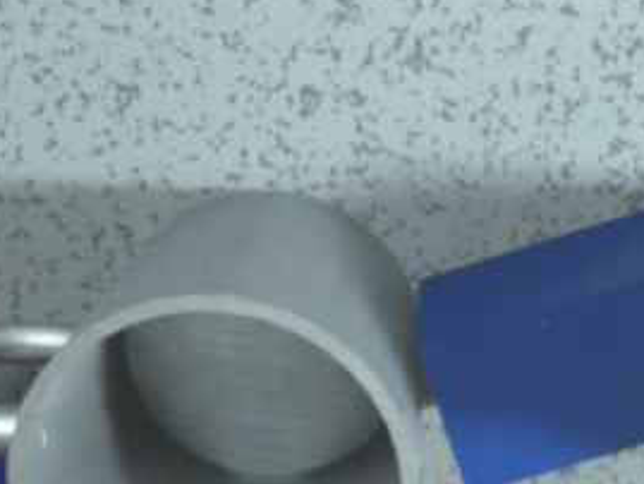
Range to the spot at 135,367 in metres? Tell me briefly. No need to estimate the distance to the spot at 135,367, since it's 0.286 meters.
It's 0.286 meters.

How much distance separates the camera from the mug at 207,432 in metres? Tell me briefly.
0.289 meters.

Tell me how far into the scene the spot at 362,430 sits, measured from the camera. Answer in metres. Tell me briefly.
The camera is 0.285 meters from the spot at 362,430.

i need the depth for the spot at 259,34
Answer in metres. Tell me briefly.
It's 0.268 meters away.

